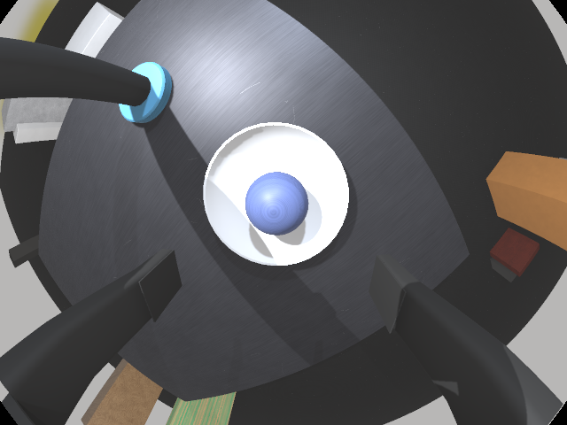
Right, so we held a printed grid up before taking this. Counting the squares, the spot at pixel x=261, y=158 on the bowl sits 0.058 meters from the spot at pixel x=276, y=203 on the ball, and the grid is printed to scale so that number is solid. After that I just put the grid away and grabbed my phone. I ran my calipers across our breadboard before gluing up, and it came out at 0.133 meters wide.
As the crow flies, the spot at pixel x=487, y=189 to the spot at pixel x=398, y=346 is 1.137 meters.
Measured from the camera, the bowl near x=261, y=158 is 0.178 meters away.
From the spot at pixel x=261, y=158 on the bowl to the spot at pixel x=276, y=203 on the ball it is 0.058 meters.
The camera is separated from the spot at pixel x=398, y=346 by 1.09 meters.
